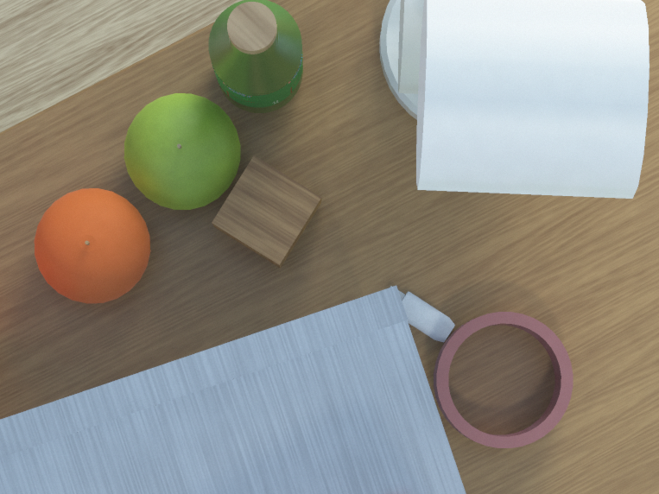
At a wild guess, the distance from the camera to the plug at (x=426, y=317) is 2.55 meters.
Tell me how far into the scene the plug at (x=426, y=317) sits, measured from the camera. 1.84 meters
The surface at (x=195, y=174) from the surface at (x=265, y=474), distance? 0.55 meters
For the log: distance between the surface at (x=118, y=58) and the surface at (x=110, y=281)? 0.84 meters
